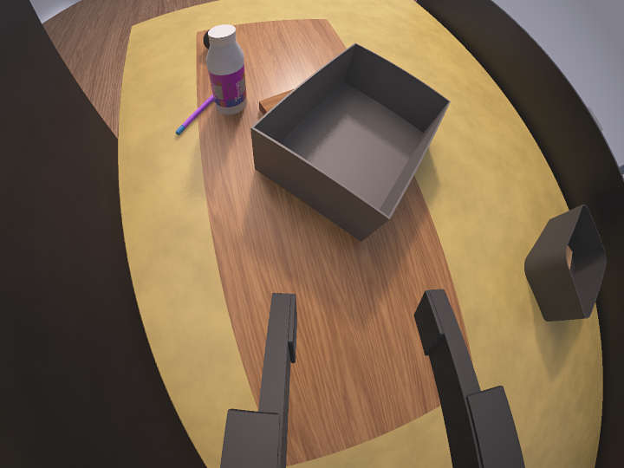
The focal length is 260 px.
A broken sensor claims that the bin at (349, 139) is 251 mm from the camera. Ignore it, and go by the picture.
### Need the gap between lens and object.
331 mm

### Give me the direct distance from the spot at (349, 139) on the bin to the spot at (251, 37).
284 mm

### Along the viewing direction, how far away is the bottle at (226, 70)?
246 mm

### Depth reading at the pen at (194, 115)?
306 mm

